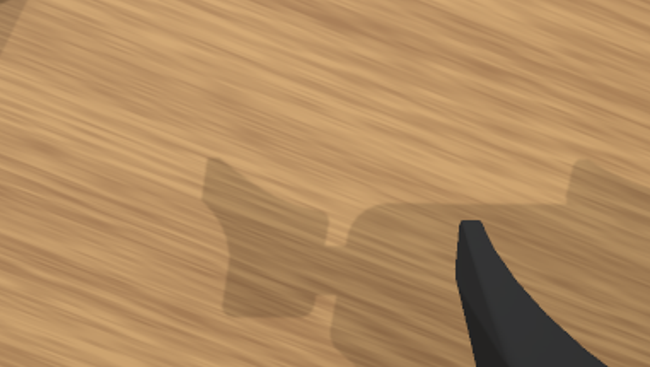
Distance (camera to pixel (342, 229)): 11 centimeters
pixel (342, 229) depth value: 11 centimeters.
